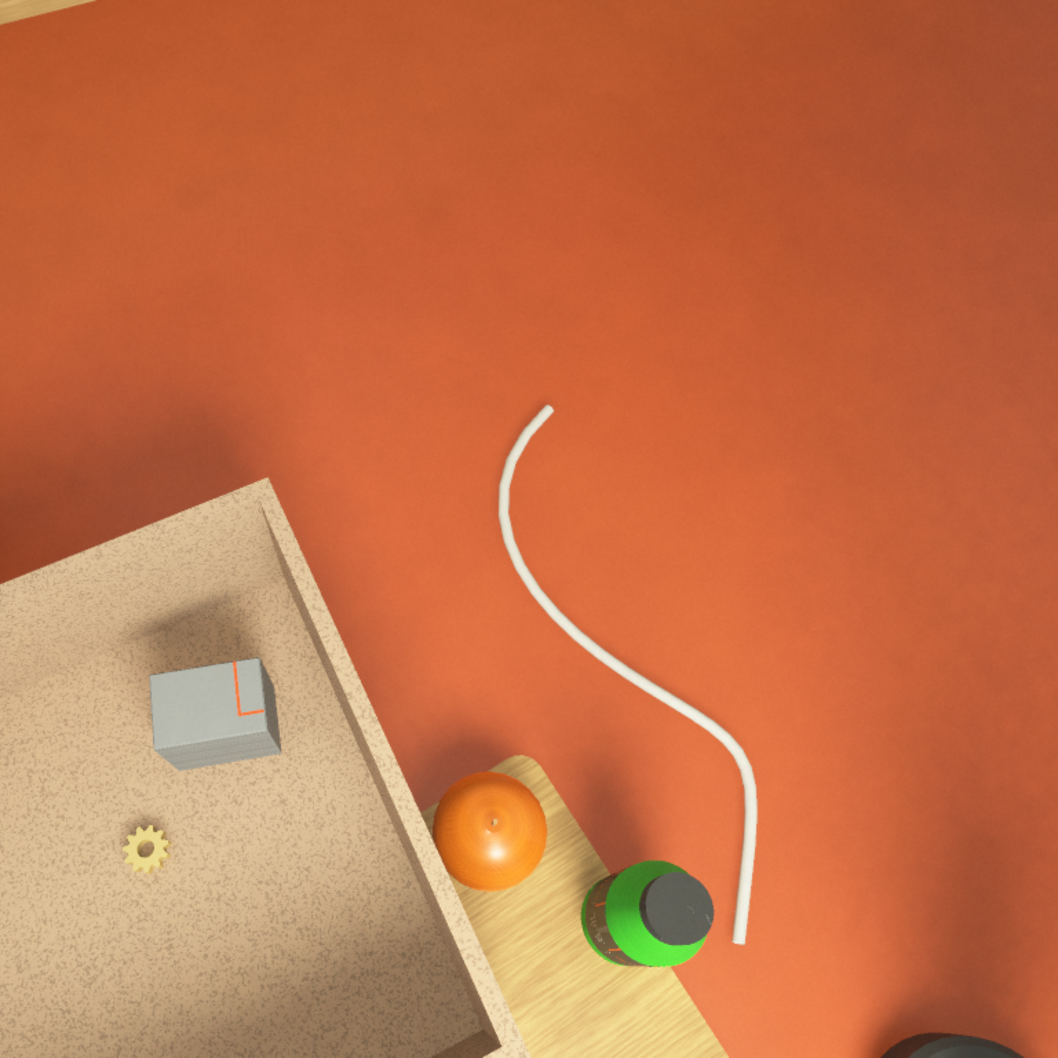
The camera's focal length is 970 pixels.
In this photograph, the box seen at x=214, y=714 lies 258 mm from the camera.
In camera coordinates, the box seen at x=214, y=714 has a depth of 258 mm.
